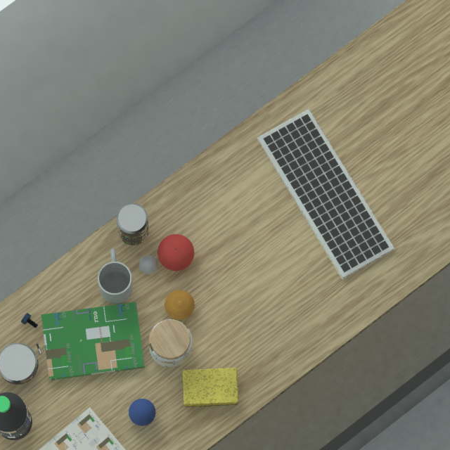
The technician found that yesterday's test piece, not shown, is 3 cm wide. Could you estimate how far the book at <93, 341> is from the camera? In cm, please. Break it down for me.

Physical size ≈ 14.0 cm
Edge pixels: (88, 308), (96, 373)
Size in the image = √((96 − 88)² + (373 − 308)²) = 65 px
Focal length ≈ 1880 px
Distance from the camera = focal length × physical size / size in the image = 1880 × 14.0 / 65 = 404.9 cm
